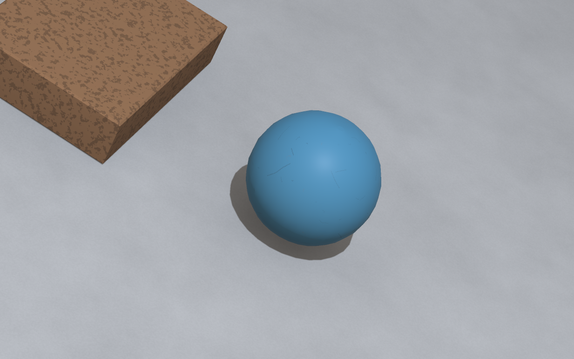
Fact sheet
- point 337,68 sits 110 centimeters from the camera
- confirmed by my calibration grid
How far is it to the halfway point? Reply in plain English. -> That would be 55 centimeters.
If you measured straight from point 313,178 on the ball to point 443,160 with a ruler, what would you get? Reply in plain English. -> I get 17 centimeters.
